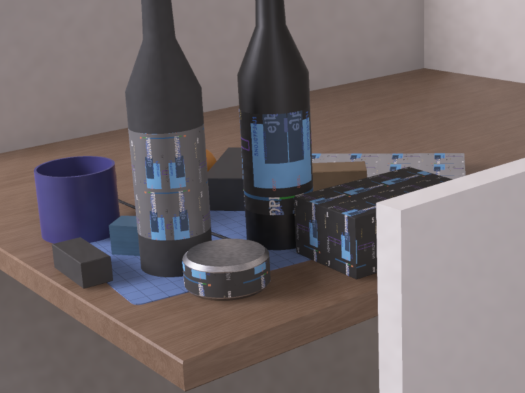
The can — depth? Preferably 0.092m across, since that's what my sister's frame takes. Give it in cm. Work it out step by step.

Physical size ≈ 8.2 cm
Endpoints: (184, 273), (269, 266)
Apparent size = √((269 - 184)² + (273 - 266)²) = 85 px
Focal length ≈ 990 px
Distance = focal length × physical size / apparent size = 990 × 8.2 / 85 = 95.5 cm
